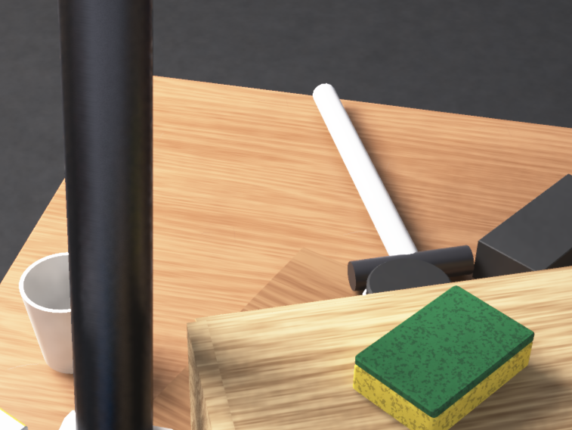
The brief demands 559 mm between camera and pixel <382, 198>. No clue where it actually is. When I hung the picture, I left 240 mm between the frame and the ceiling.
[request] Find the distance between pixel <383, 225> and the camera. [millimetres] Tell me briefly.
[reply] It's roughly 1092 mm from the lens.
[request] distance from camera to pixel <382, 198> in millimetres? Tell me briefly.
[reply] Its depth is about 1118 mm.
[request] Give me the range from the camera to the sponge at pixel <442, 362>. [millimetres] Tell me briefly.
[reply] Depth: 643 mm.
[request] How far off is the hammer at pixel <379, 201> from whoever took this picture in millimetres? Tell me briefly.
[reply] Approximately 1115 mm.
